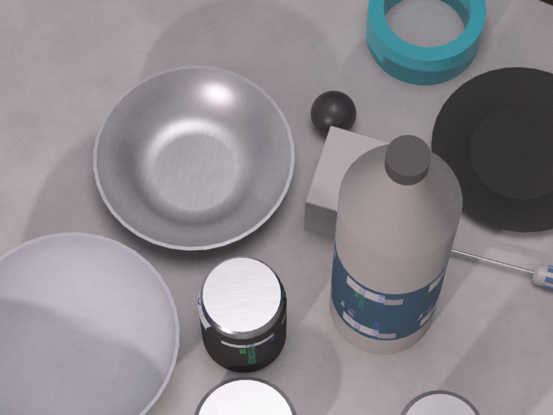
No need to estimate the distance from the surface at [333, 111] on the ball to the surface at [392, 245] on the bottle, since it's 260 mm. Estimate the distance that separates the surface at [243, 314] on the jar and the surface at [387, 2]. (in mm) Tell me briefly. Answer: It comes to 317 mm.
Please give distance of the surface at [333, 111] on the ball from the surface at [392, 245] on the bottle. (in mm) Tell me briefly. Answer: The answer is 260 mm.
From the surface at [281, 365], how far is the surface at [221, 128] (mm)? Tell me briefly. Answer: 199 mm
